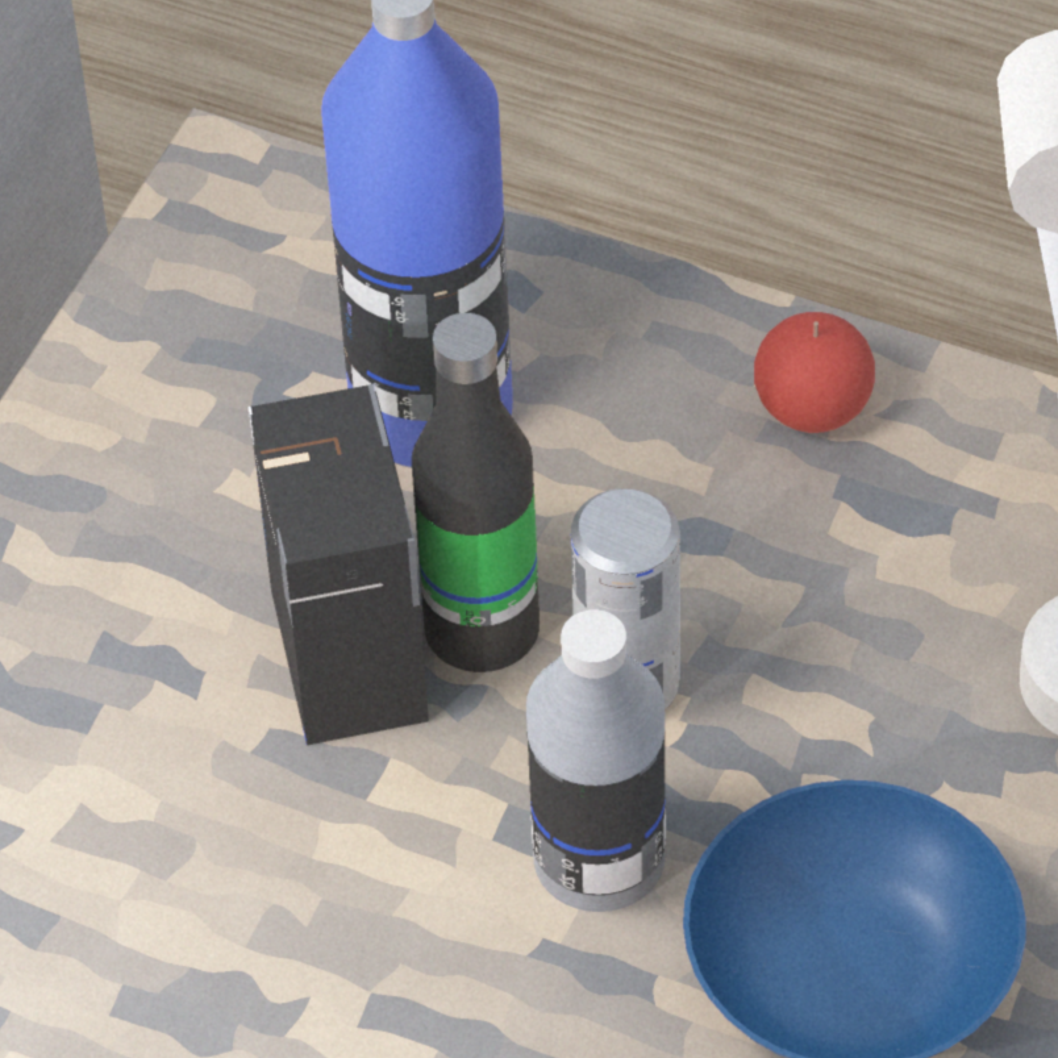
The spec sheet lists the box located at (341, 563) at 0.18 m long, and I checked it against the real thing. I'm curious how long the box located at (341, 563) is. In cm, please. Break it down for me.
True span ≈ 18.0 cm (your figure)
Answer: 18.0 cm
